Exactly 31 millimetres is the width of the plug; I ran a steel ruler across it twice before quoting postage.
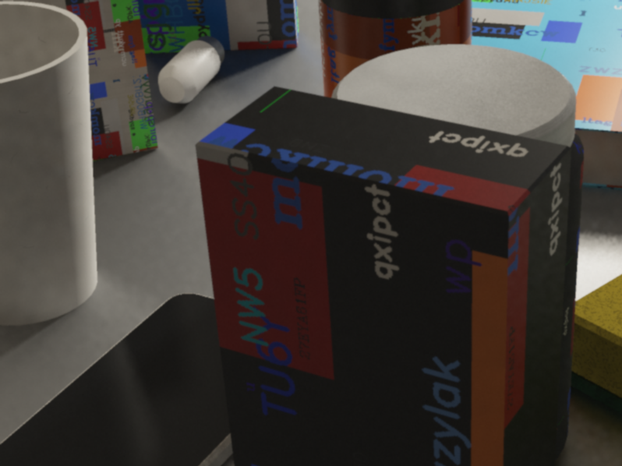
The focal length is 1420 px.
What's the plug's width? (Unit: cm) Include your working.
Actual size = 3.1 cm, as given
There's nothing to calculate: the width is 3.1 cm.
